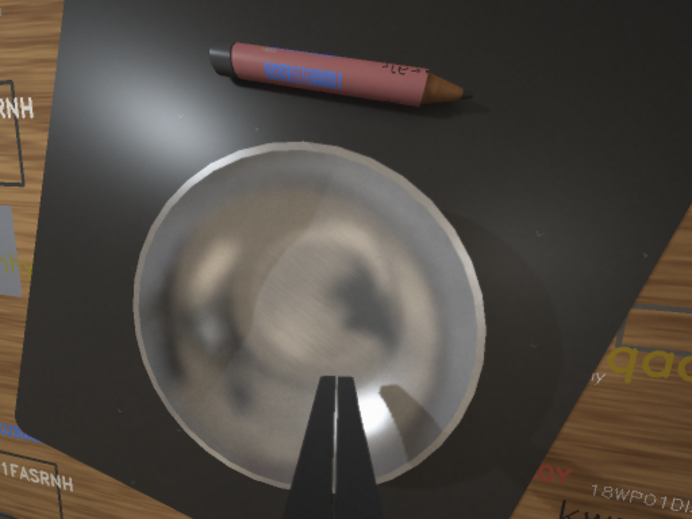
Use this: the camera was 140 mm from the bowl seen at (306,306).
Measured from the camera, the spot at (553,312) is 125 mm away.
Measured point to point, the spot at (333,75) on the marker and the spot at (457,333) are 131 mm apart.
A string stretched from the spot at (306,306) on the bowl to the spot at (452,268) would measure 81 mm.
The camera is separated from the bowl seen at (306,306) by 140 mm.
